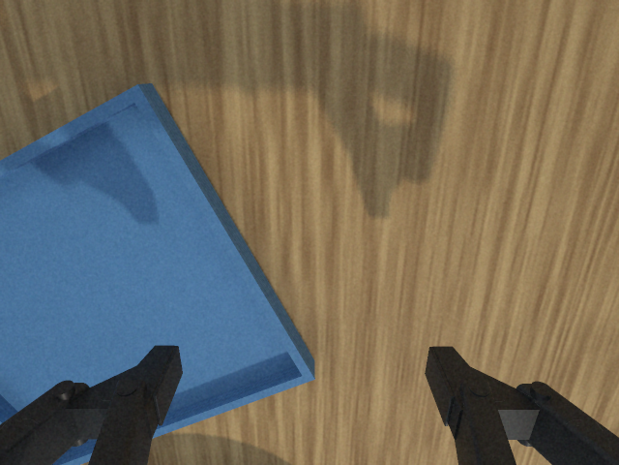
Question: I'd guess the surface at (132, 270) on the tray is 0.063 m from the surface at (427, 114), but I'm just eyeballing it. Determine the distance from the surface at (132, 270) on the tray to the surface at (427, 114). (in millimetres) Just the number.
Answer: 115

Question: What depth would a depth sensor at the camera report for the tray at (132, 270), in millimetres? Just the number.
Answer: 139

